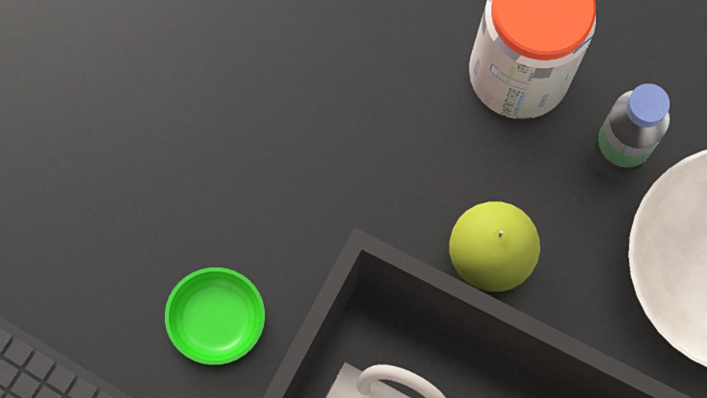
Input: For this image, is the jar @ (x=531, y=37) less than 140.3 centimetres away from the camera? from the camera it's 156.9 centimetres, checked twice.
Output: nope
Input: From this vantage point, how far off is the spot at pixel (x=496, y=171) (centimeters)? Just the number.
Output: 172.1
